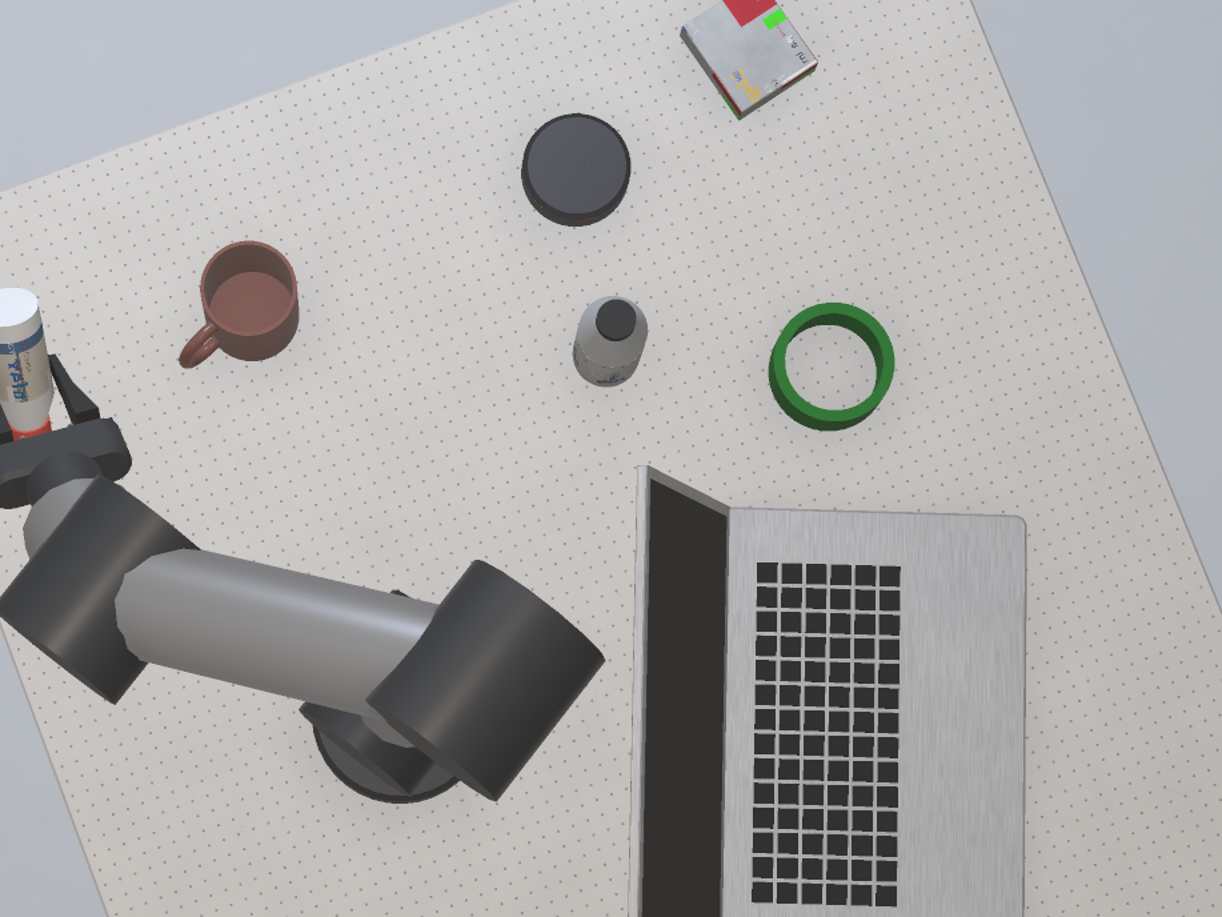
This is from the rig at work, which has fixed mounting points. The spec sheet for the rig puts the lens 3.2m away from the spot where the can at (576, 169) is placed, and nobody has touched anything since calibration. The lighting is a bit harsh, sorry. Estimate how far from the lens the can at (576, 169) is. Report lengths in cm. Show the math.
Distance ~ 320.0 cm (given)
Answer: 320.0 cm
